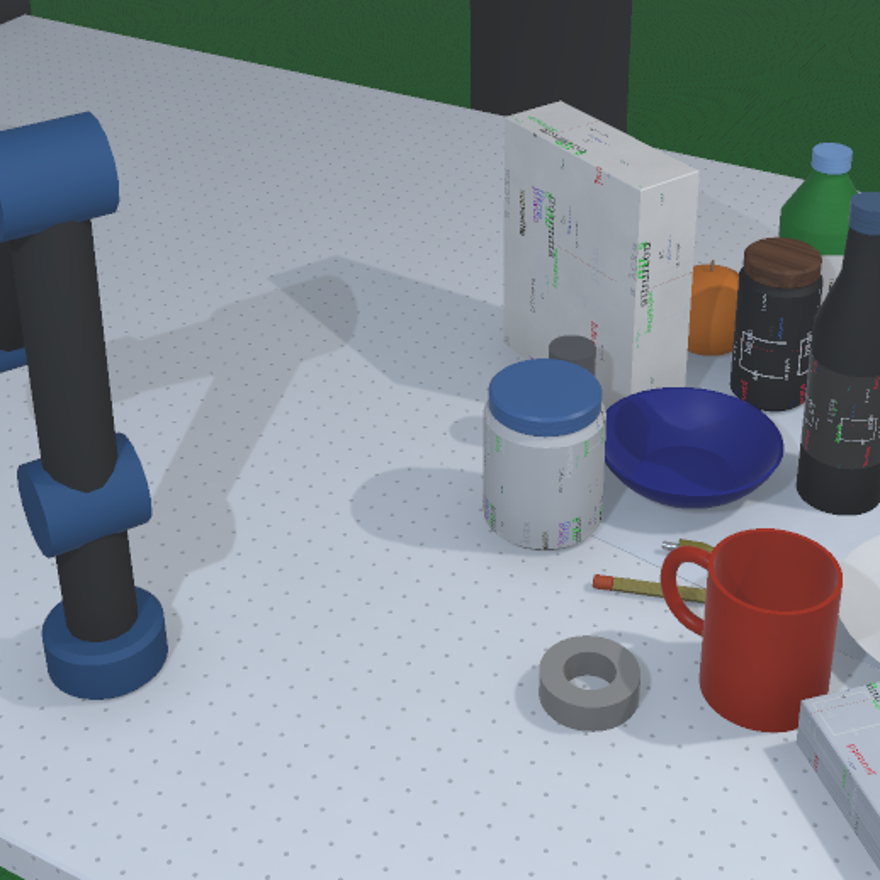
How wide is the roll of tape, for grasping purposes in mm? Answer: Somewhere near 59mm.
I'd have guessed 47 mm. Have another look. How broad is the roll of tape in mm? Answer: Around 59mm, I'd say.
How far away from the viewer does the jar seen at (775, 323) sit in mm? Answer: Its depth is about 1169mm.
